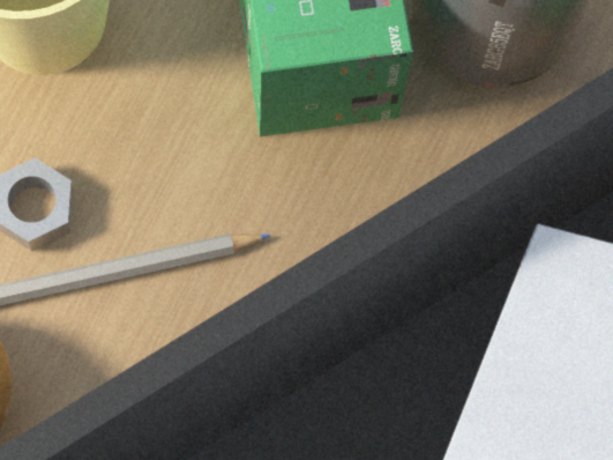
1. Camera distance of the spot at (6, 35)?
950 mm
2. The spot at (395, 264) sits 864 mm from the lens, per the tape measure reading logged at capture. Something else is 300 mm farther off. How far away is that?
1164 mm
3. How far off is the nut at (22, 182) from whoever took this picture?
995 mm
